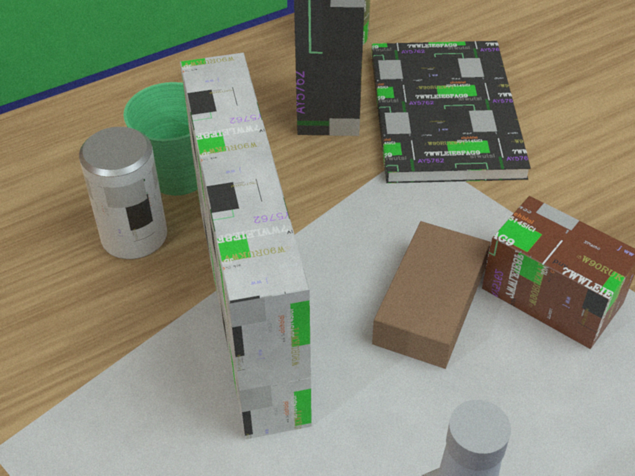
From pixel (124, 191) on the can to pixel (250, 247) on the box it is 21 centimetres.
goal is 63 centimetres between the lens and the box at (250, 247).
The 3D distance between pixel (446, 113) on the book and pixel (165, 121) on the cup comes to 31 centimetres.
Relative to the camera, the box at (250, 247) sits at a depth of 69 centimetres.
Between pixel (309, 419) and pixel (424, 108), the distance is 41 centimetres.
